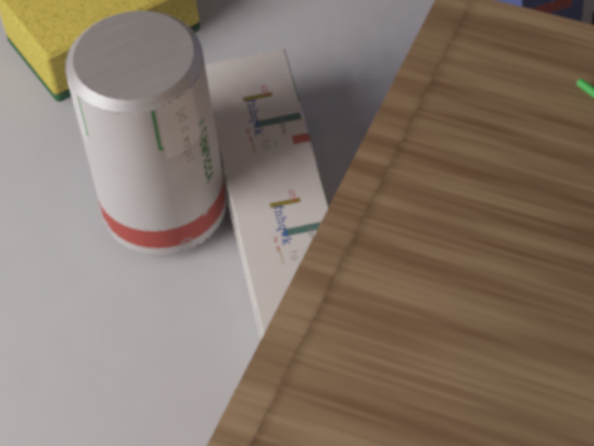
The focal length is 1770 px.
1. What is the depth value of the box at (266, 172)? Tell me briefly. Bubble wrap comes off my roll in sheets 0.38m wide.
0.914m or so.
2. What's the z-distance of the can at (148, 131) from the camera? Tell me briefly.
About 0.849m.
